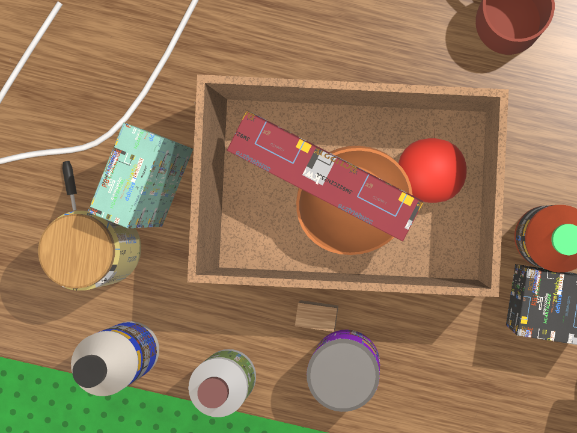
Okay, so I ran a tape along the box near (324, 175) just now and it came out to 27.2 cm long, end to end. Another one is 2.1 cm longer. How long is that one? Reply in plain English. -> That would be 29.3 cm.
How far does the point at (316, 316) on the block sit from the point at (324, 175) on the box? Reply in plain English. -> It comes to 25 cm.
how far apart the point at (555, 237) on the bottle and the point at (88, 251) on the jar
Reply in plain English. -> Straight line: 64.1 cm.
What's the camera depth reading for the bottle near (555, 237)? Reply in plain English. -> 163.8 cm from the camera.
